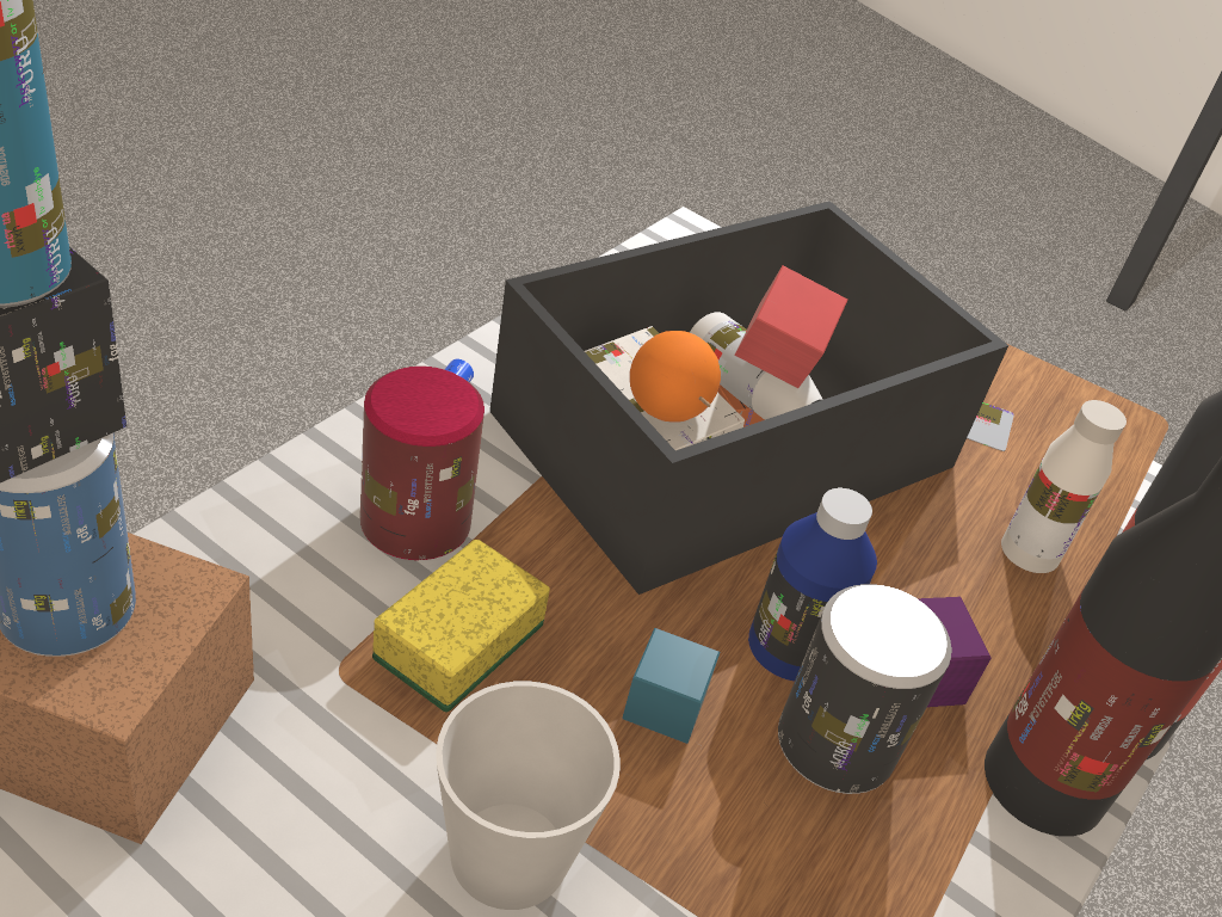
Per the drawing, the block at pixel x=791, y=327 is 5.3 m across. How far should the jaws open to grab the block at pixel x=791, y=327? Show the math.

5.3 m can't be right, so I'll go by the picture.
Depth ≈ 88.5 cm
Edge pixels: (756, 310), (826, 345)
Size in pixels = √((826 − 756)² + (345 − 310)²) = 78 px
Focal length ≈ 1300 px
Actual size = depth × size in pixels ÷ focal length = 88.5 × 78 ÷ 1300 = 5.3 cm
